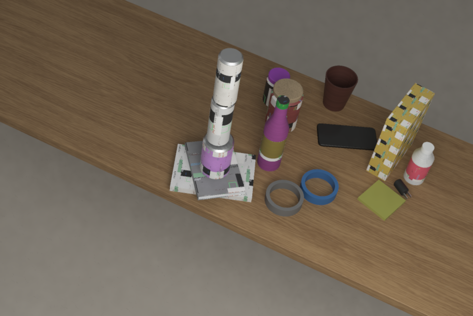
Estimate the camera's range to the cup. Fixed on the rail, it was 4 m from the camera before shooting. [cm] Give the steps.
Distance from the camera = 400.0 cm (your figure)
So the depth is 400.0 cm.
